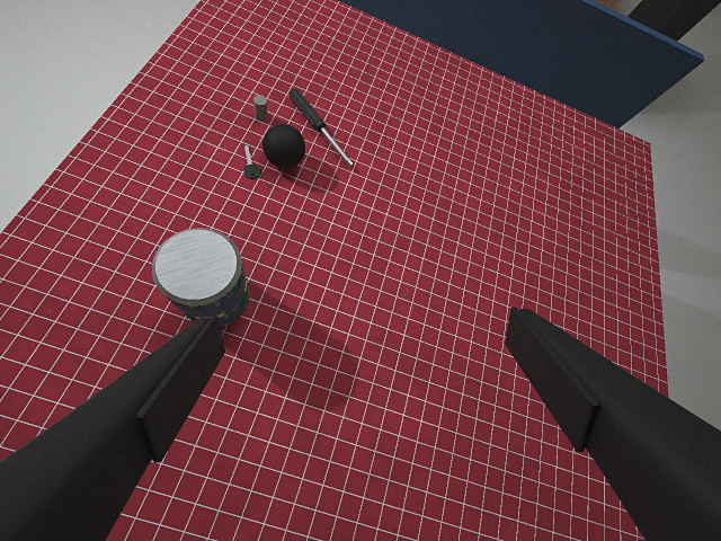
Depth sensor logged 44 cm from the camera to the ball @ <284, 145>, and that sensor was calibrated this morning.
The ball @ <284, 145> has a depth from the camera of 44 cm.
